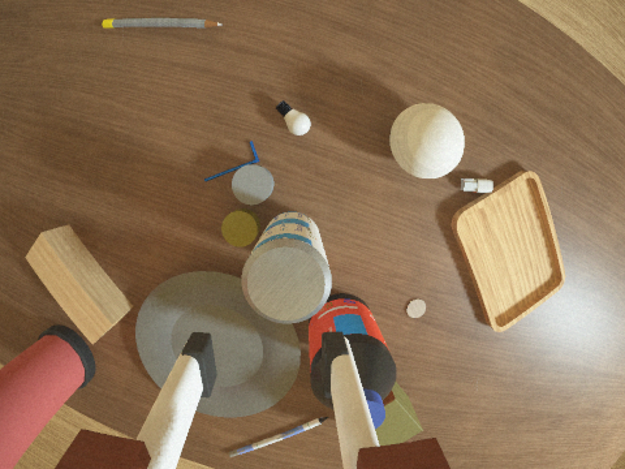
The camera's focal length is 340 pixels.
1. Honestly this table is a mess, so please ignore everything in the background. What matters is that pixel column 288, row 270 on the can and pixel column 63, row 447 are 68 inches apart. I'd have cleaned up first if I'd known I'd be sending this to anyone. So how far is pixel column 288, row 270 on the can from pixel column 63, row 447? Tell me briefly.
Straight line: 68 inches.
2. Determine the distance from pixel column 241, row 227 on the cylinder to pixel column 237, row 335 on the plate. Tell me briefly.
3.8 inches
